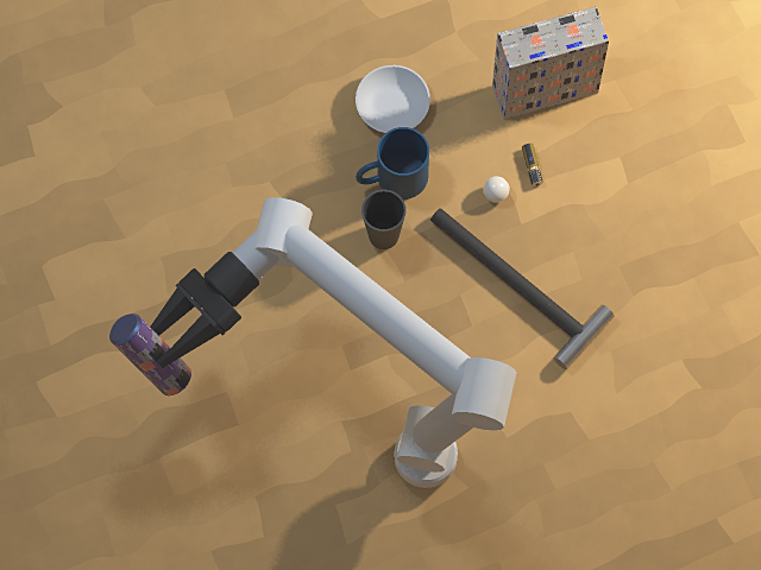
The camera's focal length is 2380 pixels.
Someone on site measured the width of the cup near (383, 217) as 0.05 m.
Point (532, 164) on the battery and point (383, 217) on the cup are 0.2 m apart.
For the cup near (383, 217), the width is 0.05 m.
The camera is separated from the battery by 2.99 m.
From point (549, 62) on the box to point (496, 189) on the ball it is 0.18 m.
